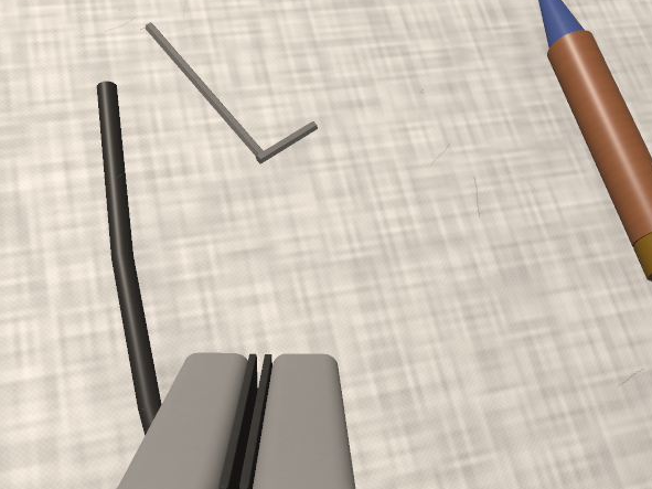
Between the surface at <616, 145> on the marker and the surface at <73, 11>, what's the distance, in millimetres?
Approx. 192 millimetres

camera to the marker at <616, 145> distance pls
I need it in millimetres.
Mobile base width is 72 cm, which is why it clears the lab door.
Approx. 259 millimetres

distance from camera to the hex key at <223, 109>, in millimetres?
Approx. 255 millimetres

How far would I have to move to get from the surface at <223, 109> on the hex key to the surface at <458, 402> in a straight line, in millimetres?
Approx. 121 millimetres

